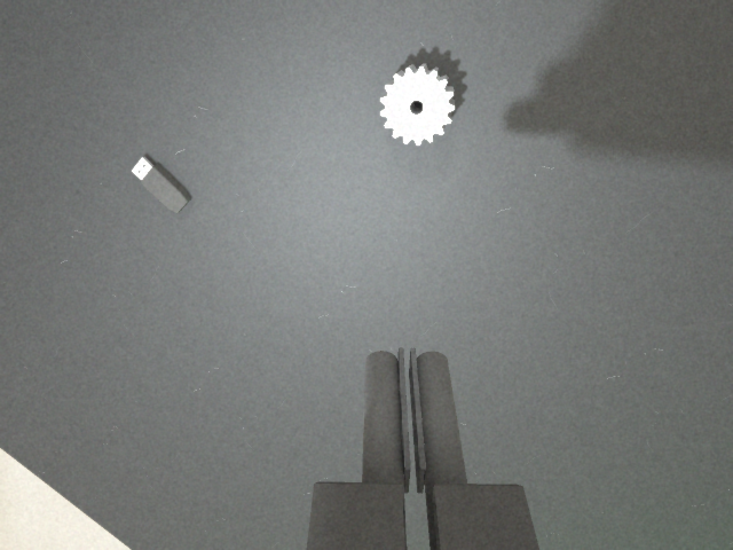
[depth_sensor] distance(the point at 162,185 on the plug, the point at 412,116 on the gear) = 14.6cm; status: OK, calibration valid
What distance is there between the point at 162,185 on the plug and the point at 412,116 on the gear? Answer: The answer is 14.6cm.
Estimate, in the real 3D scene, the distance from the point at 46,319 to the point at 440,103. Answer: I get 31.3cm.
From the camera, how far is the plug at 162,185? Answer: The depth is 25.8cm.
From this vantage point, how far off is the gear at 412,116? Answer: 20.5cm from the camera.
